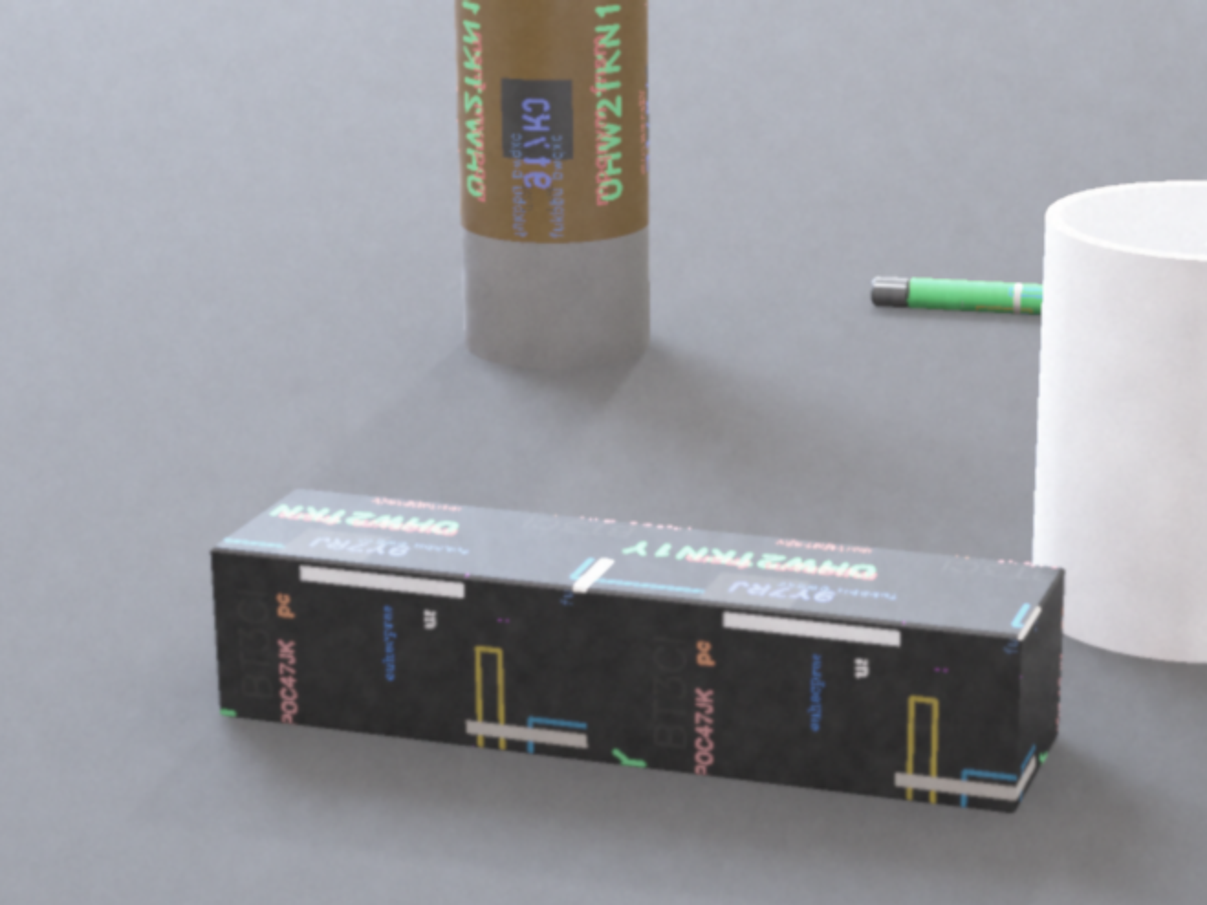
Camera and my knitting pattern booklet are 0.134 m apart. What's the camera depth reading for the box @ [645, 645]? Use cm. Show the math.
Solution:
Actual span: about 19.0 cm
Endpoints: (213, 605), (1058, 692)
Apparent span = sqrt((1058 - 213)^2 + (692 - 605)^2) = 849 px
Focal length: about 3140 px
Depth = focal length * actual span / apparent span = 3140 * 19.0 / 849 = 70.3 cm
